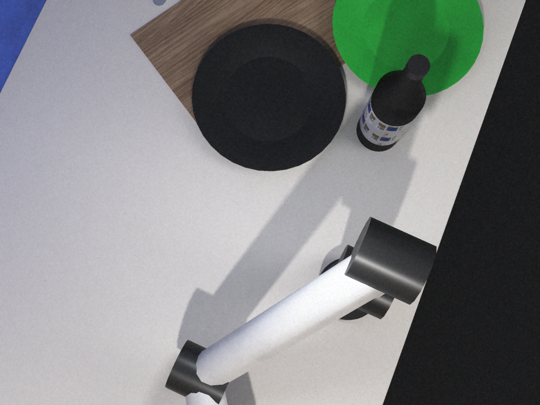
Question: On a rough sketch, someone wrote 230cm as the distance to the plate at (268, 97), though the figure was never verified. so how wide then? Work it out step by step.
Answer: Depth ≈ 119.5 cm
Endpoints: (192, 93), (345, 101)
Span in the image = sqrt((345 - 192)^2 + (101 - 93)^2) = 153 px
Focal length ≈ 700 px
Actual span = depth * span in the image / focal length = 119.5 * 153 / 700 = 26.1 cm
